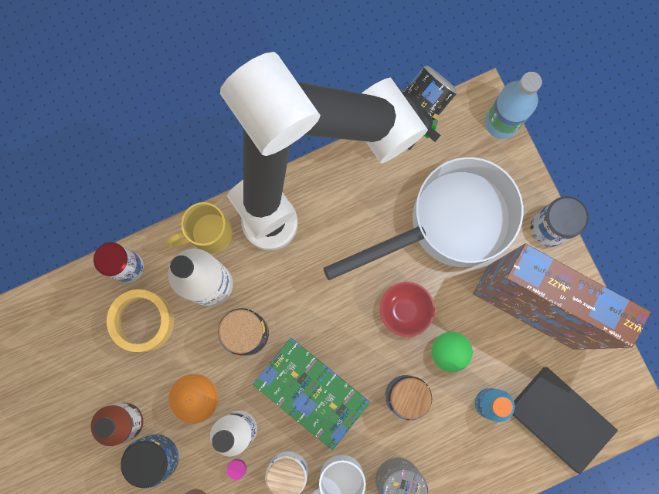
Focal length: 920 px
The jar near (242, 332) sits 1.42 m from the camera.
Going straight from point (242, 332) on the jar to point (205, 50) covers 1.049 m.
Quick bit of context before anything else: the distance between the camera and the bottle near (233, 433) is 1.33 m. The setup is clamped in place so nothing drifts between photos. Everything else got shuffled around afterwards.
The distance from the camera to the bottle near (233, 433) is 1.33 m.
